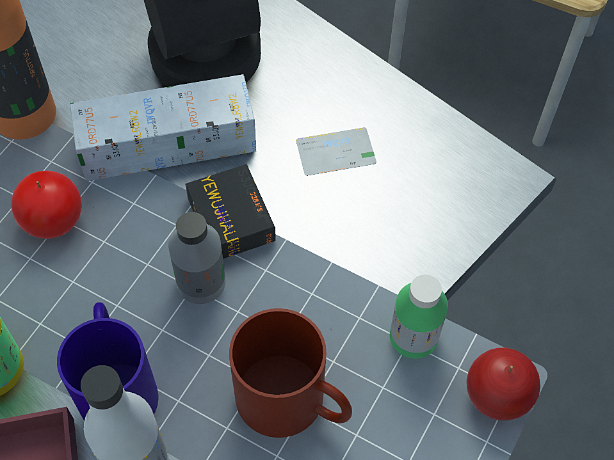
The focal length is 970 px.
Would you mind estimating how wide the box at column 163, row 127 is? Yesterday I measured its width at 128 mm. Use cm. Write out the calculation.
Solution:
Real size = 12.8 cm, as given
No estimate is needed, so the answer is 12.8 cm.
